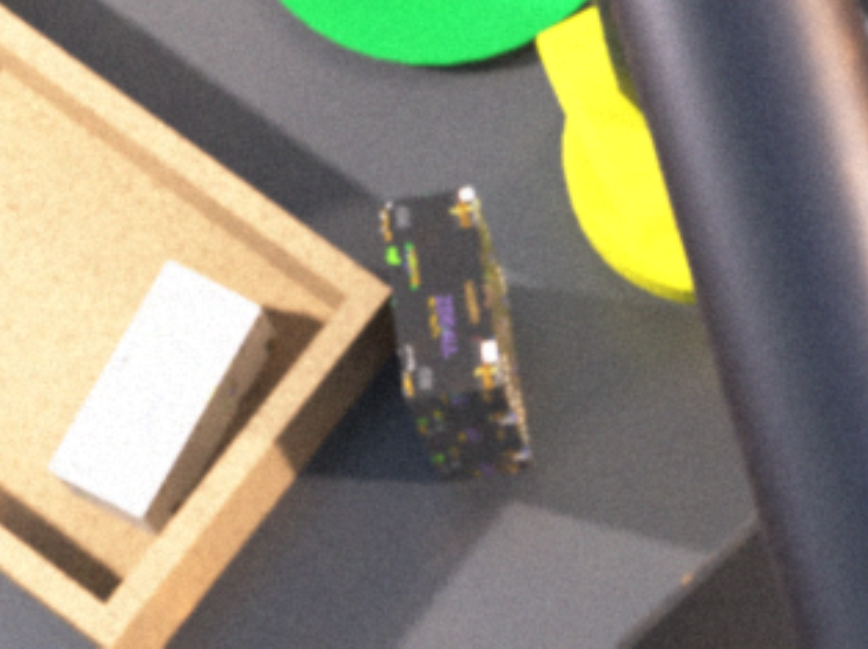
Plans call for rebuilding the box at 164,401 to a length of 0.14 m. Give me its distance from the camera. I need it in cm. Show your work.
Actual size: about 11.2 cm
Opposite edges: (103, 508), (228, 290)
Size in pixels = sqrt((228 - 103)^2 + (508 - 290)^2) = 251 px
Focal length: about 4120 px
Distance = focal length * actual size / size in pixels = 4120 * 11.2 / 251 = 183.8 cm
